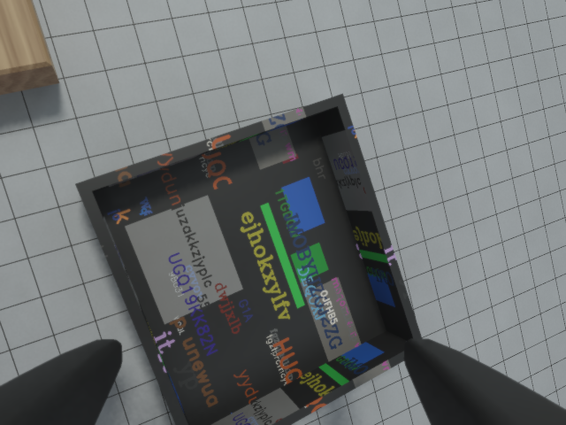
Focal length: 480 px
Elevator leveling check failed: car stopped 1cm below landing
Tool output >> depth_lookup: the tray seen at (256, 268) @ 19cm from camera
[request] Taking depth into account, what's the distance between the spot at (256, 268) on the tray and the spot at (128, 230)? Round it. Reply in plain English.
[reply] Measured point to point, the spot at (256, 268) on the tray and the spot at (128, 230) are 5cm apart.
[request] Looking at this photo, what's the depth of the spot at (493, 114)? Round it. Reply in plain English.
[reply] The distance from the camera to the spot at (493, 114) is 23cm.
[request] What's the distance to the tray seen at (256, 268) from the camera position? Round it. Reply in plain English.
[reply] The distance from the camera to the tray seen at (256, 268) is 19cm.
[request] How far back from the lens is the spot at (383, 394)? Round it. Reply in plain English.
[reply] Measured from the camera, the spot at (383, 394) is 21cm away.
